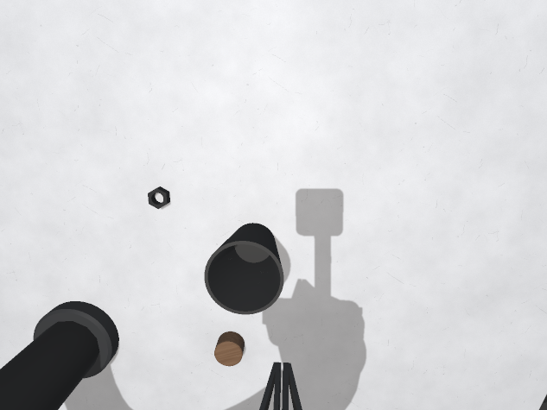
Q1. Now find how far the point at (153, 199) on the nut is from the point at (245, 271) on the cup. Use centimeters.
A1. 12.1 centimeters

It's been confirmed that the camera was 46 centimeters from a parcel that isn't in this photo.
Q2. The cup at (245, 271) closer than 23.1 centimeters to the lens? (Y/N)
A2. N

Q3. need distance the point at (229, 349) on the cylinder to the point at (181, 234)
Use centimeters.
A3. 13.7 centimeters

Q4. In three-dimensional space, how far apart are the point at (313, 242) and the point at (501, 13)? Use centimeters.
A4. 27.5 centimeters

